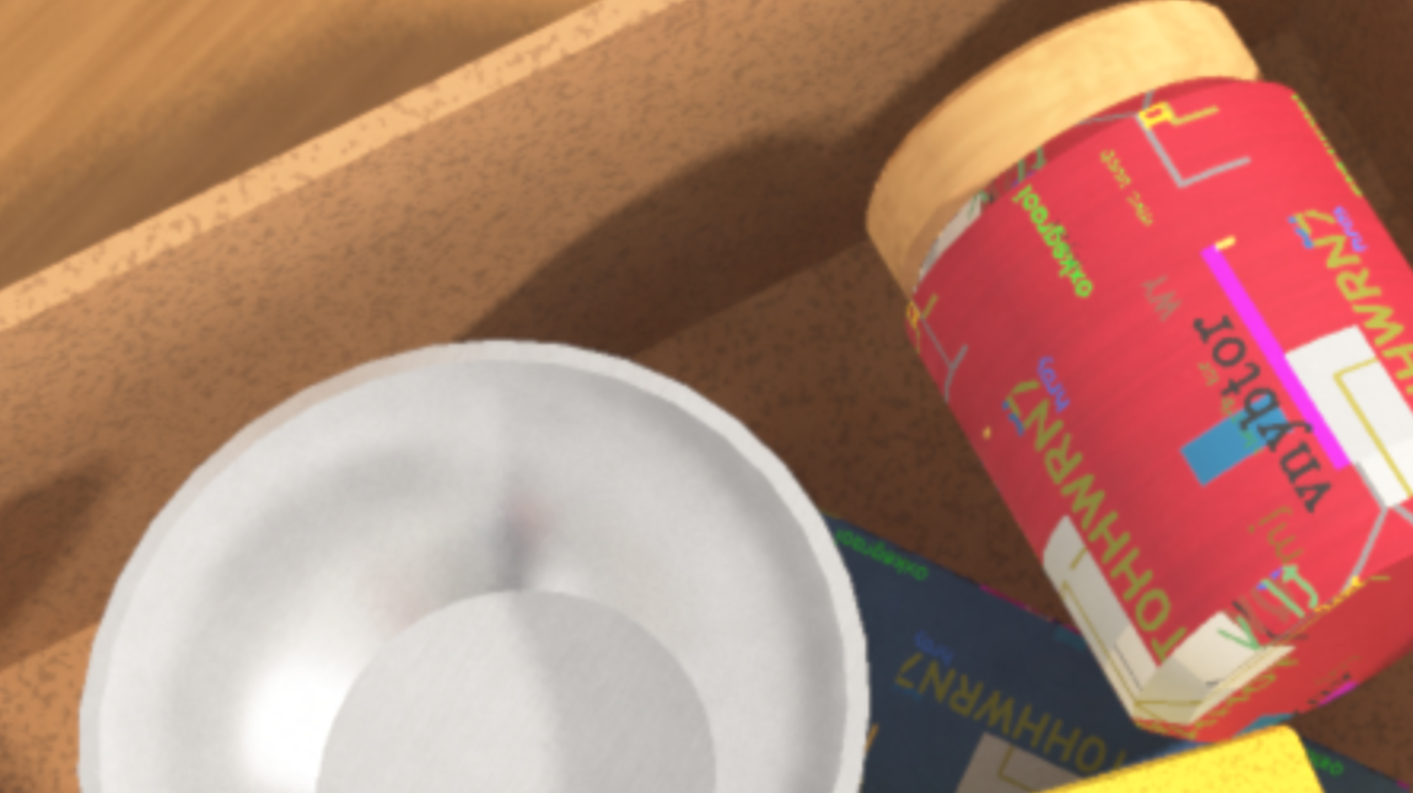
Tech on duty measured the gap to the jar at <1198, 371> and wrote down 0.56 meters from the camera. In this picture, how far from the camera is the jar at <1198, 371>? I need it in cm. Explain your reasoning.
Distance ~ 56.0 cm, as given
No estimate is needed, so the answer is 56.0 cm.
